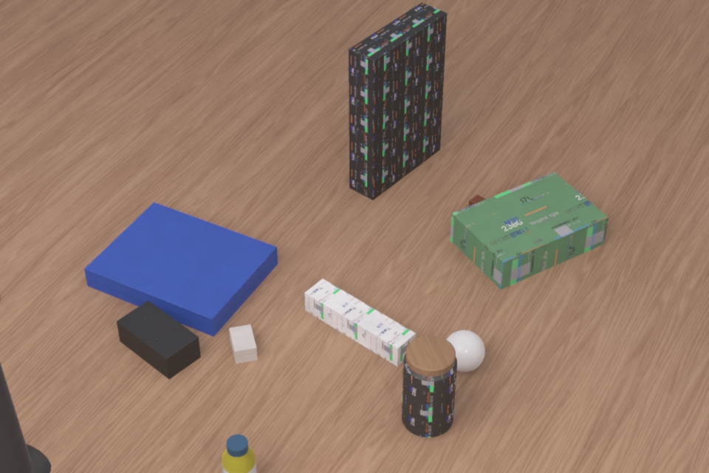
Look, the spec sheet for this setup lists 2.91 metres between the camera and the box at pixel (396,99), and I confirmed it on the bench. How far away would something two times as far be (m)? 5.82 metres
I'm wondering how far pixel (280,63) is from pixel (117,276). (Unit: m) 0.96 metres
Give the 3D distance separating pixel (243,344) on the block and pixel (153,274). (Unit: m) 0.28 metres
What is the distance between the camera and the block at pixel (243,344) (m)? 2.62 metres
